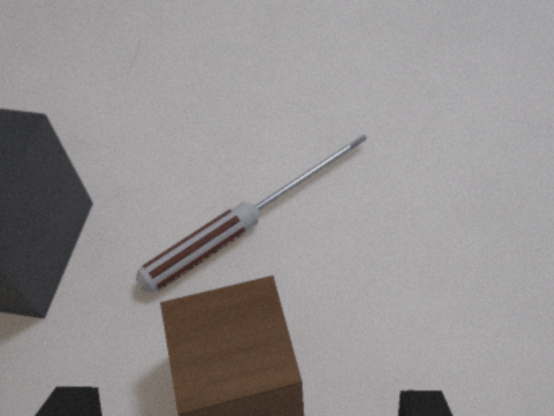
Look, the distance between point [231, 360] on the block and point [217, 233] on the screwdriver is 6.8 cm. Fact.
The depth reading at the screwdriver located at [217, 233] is 24.3 cm.
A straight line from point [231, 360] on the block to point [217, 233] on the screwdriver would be 6.8 cm long.
